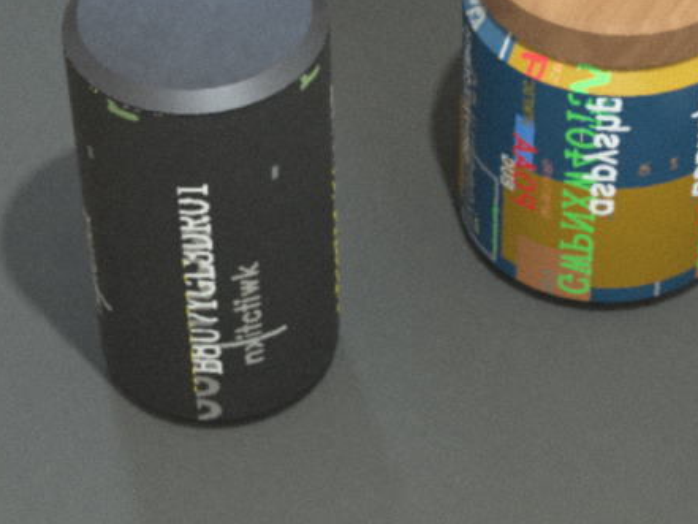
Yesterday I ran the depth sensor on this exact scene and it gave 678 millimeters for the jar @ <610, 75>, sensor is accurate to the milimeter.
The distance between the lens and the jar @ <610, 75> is 678 millimeters.
